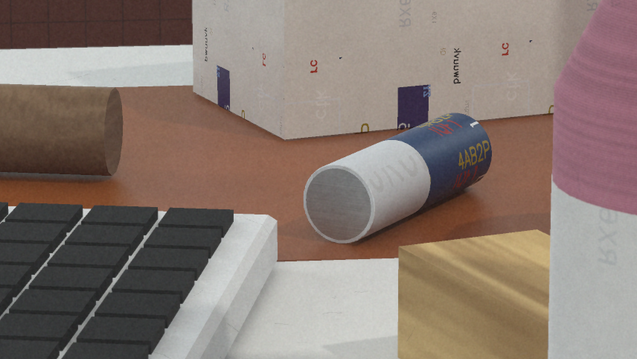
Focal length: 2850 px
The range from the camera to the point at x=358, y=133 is 85.6 cm.
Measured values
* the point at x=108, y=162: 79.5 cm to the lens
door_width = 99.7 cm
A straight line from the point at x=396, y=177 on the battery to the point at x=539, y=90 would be 15 cm long.
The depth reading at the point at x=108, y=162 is 79.5 cm.
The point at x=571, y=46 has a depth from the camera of 87.9 cm.
